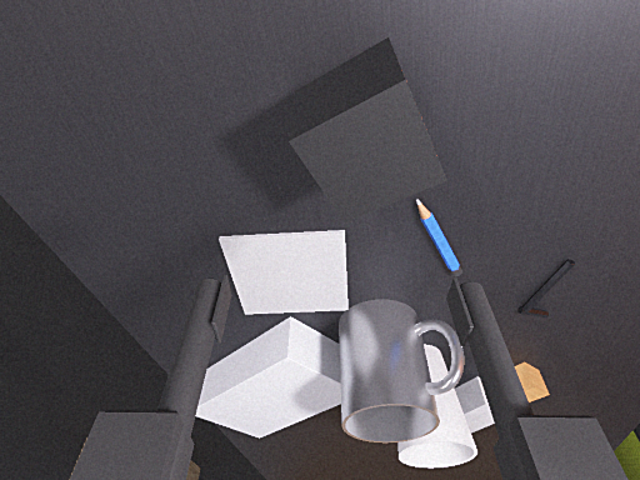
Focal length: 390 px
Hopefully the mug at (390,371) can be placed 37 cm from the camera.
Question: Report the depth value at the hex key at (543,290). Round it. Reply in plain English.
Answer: I'd say 36 cm.

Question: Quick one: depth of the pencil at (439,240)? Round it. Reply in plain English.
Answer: It's about 31 cm away.

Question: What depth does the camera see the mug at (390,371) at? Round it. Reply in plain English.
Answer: Looks like 32 cm.

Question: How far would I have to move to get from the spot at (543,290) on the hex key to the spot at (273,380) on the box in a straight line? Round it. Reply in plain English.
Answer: Roughly 27 cm in a straight line.

